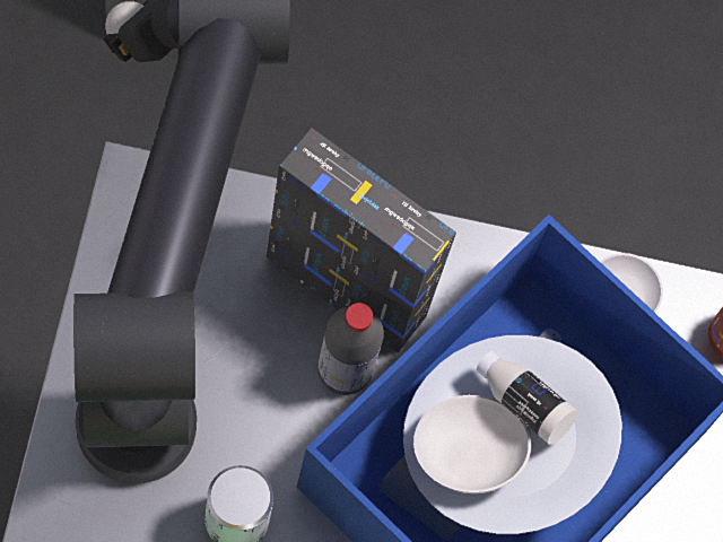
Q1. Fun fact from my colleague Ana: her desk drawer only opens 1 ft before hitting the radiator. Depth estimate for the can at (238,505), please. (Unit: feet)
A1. Roughly 8.1 ft

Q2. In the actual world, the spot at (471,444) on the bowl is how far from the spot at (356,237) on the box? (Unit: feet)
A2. Roughly 0.9 ft

